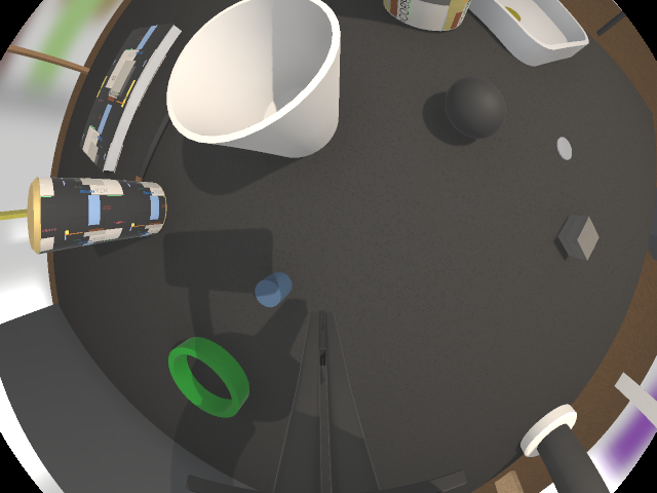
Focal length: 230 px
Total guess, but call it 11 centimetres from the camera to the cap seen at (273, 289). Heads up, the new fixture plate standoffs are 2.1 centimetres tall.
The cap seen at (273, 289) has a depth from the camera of 15 centimetres.
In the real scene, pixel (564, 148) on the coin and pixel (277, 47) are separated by 24 centimetres, point to point.
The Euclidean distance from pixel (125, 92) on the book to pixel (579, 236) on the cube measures 47 centimetres.
